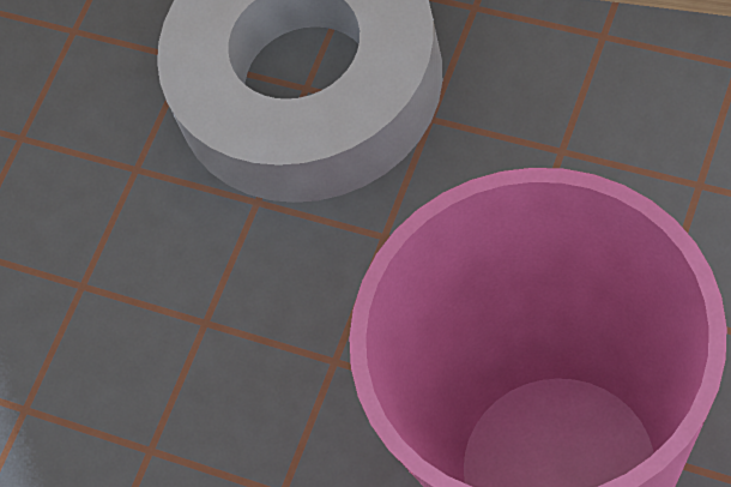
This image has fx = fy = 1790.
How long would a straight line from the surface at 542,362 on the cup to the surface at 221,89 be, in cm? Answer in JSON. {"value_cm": 10.1}
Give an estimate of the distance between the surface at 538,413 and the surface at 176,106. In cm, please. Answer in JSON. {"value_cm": 11.2}
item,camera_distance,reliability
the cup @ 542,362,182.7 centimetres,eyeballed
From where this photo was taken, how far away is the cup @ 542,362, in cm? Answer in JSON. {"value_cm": 38.9}
